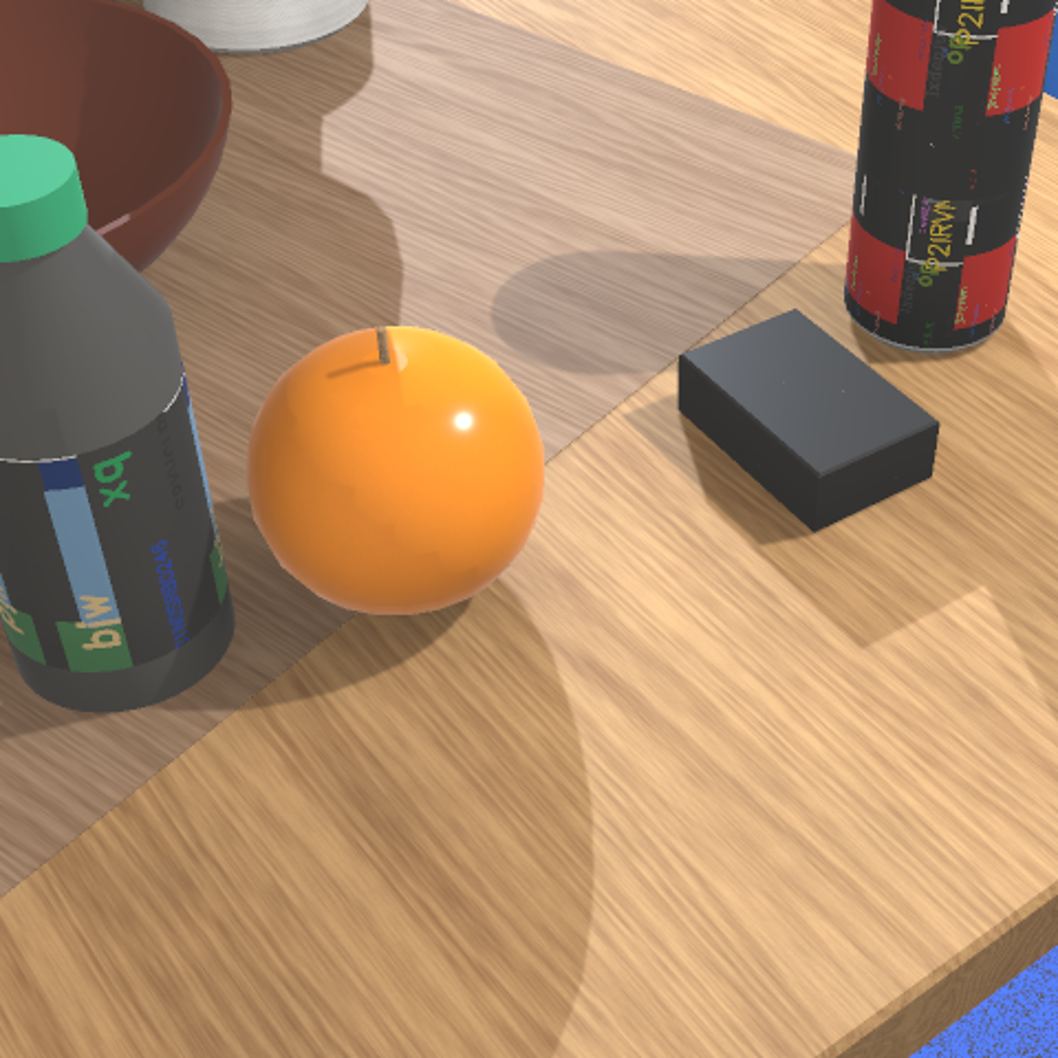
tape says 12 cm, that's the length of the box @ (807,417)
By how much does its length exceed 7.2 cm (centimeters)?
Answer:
4.8 cm
